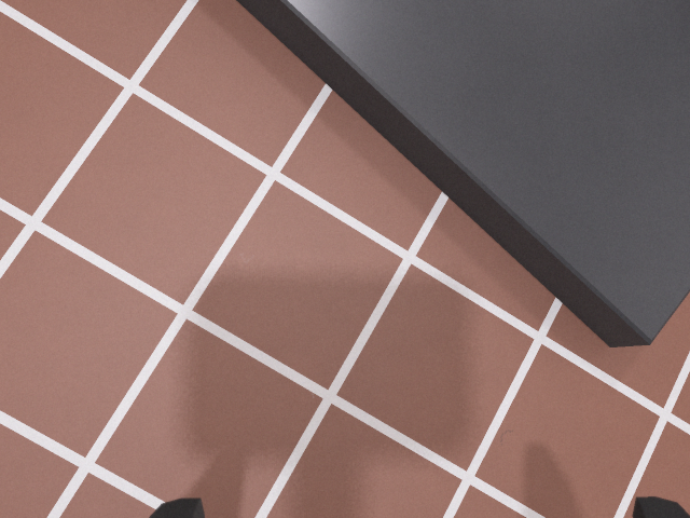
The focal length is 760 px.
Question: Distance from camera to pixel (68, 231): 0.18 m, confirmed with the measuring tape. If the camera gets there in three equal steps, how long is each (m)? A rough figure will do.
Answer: 0.06 m

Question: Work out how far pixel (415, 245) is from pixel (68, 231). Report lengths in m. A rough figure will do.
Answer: 0.08 m

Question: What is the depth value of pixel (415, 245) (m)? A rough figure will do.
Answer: 0.19 m

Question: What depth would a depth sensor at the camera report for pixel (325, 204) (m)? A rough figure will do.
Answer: 0.19 m

